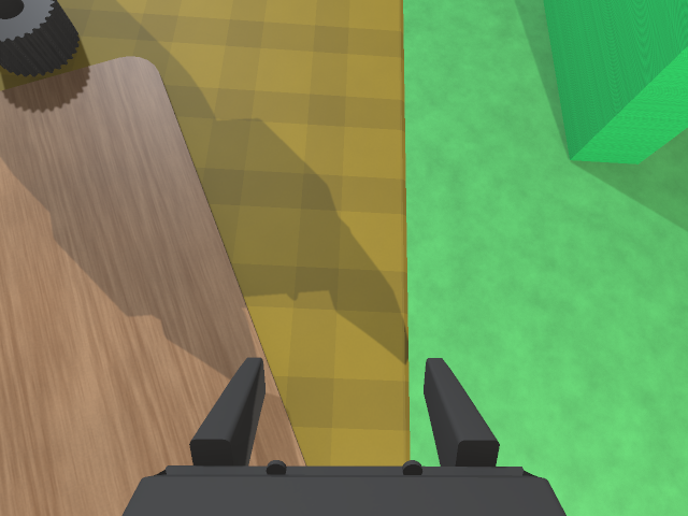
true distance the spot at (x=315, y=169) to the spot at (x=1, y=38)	14.8 cm.
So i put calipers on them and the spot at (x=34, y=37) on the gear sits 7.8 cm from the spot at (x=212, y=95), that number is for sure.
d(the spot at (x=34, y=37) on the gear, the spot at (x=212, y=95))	7.8 cm.
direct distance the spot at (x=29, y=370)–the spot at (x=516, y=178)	96.9 cm.
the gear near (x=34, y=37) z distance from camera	18.3 cm.
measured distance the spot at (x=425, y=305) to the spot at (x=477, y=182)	32 cm.
